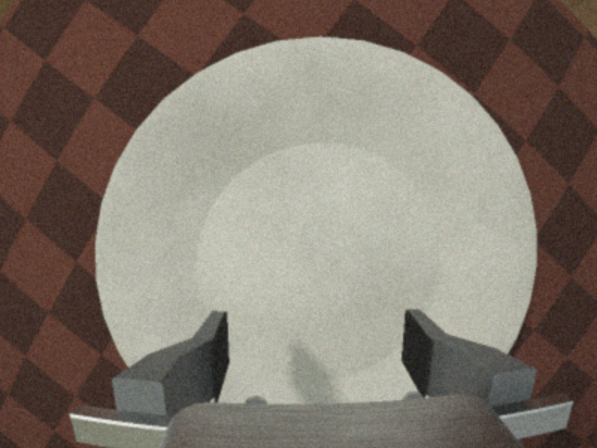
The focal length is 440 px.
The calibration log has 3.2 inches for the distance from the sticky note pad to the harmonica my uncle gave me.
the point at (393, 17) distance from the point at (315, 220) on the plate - 4.1 inches.
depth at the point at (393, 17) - 7.4 inches.
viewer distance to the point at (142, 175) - 7.1 inches.
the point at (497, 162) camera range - 7.2 inches.
